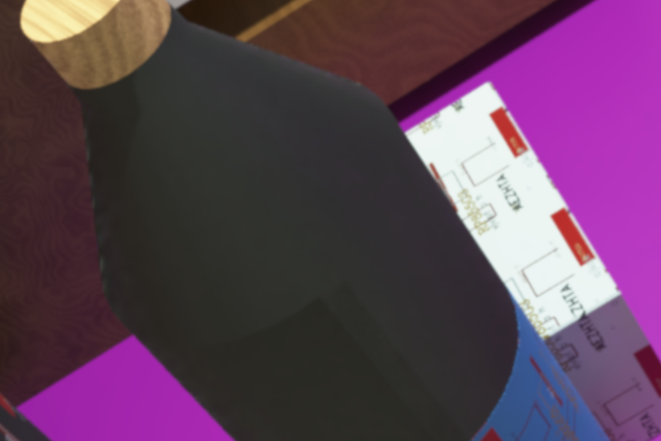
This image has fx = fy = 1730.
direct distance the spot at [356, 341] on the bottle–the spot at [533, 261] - 0.186 metres
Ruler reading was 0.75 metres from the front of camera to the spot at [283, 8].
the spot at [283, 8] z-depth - 0.75 metres
